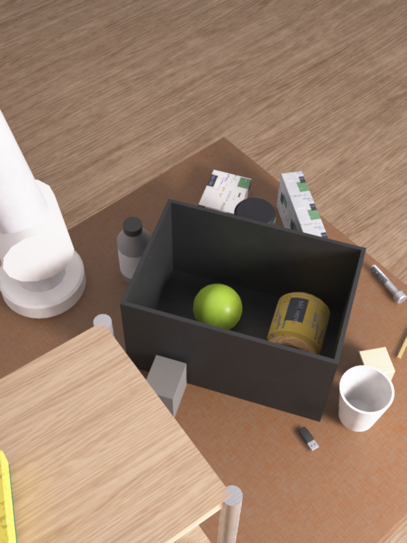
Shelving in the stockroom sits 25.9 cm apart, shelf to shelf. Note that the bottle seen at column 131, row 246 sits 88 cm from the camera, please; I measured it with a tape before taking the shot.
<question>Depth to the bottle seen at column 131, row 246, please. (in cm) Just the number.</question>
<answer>88</answer>
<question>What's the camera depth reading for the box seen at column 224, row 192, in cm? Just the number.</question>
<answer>100.1</answer>
